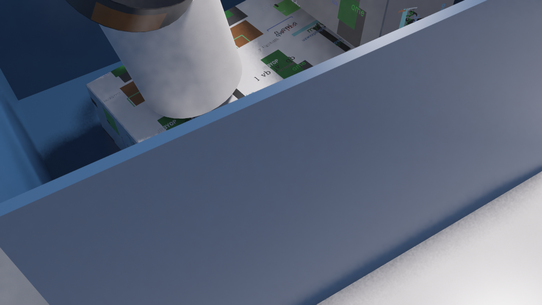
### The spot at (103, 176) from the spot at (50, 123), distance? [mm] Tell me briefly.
Just about 332 mm.

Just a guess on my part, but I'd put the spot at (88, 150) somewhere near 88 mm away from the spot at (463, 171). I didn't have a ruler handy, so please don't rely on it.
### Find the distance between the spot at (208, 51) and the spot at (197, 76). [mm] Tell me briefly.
About 18 mm apart.

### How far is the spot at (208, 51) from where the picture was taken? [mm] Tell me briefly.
Its depth is about 358 mm.

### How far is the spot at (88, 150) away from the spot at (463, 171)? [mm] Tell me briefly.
Roughly 294 mm in a straight line.

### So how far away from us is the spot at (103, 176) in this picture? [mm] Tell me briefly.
Maybe 174 mm.

